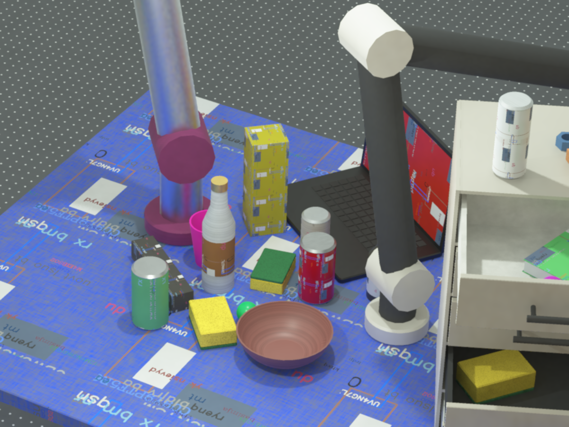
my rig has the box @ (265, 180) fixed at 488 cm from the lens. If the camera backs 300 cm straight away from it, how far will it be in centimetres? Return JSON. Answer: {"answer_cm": 788}
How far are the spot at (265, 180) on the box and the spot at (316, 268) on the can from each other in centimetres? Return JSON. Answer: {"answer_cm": 29}
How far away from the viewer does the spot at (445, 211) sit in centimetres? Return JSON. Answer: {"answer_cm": 486}
